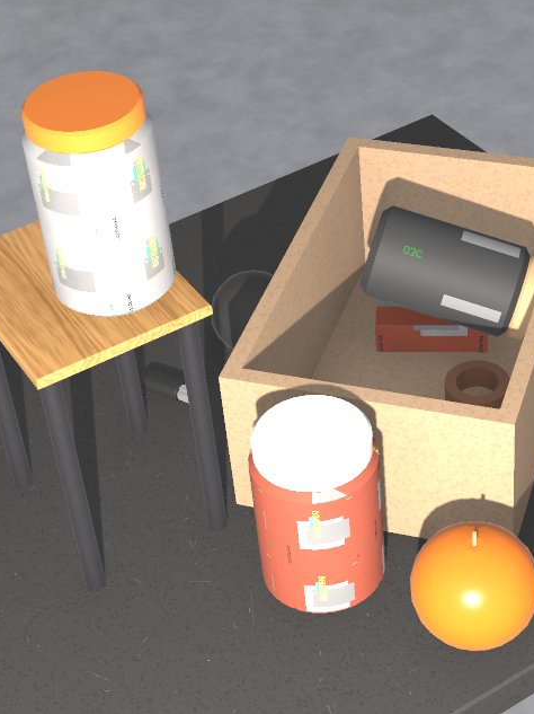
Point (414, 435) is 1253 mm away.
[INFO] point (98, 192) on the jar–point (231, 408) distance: 261 mm.
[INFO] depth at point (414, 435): 1253 mm.
